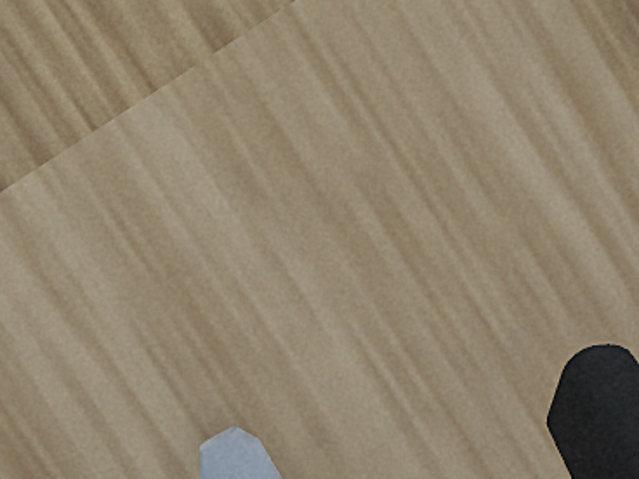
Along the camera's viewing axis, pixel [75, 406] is 191 millimetres out.
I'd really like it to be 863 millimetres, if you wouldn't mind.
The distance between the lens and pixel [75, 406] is 191 millimetres.
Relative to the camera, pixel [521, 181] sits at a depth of 197 millimetres.
